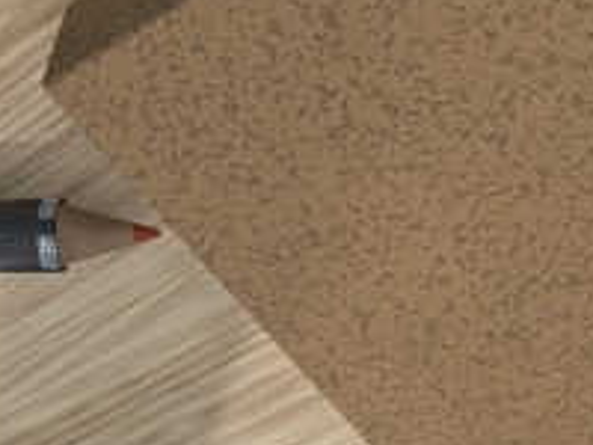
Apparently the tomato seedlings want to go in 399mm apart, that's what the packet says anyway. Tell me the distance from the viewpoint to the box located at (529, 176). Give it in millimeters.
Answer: 228mm.
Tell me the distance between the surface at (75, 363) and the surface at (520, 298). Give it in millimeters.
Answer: 122mm.
